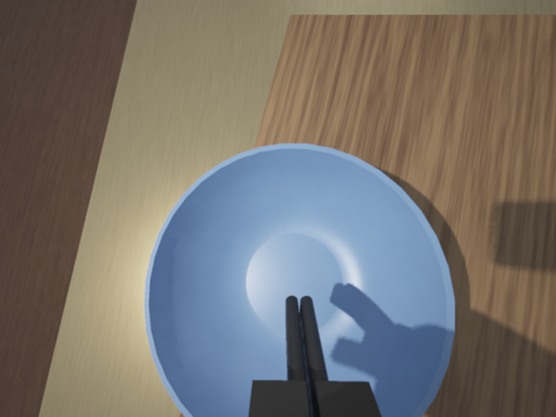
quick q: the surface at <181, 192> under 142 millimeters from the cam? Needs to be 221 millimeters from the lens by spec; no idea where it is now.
no
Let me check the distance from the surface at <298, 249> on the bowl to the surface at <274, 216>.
Approximately 27 millimeters.
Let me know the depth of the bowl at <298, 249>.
170 millimeters.
